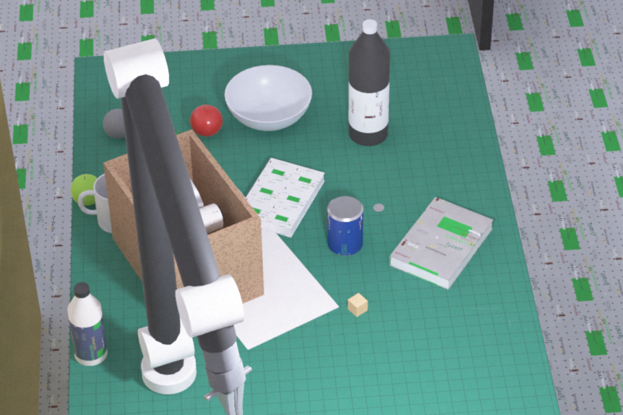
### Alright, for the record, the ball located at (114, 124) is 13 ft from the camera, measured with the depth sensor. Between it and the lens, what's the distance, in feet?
13

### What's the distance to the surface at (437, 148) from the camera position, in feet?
13

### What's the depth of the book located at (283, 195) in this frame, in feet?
13

